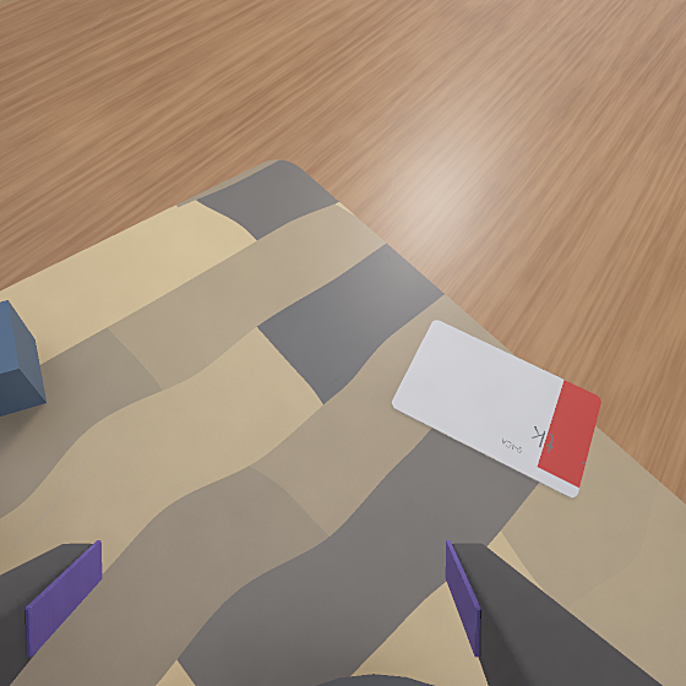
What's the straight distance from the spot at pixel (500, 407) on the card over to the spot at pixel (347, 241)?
11.5 cm
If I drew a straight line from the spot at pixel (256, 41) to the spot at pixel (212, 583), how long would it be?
34.8 cm
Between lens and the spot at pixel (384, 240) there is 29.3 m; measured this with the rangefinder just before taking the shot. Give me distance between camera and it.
29.3 m can't be right. It looks like about 29.3 cm.
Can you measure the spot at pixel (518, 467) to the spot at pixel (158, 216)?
21.2 cm
